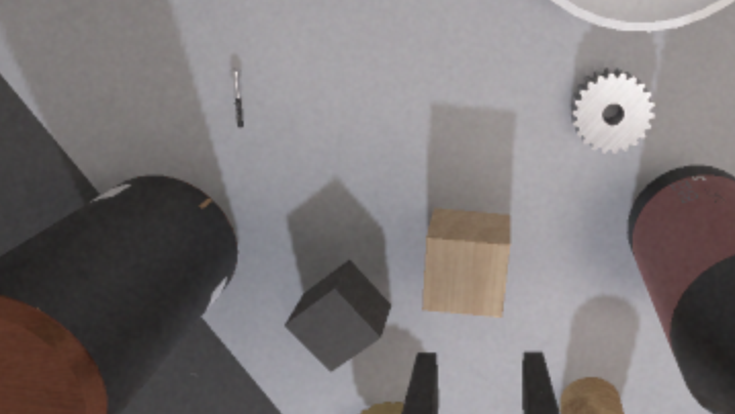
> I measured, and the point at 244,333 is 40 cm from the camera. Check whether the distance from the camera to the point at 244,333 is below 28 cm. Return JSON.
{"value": false}
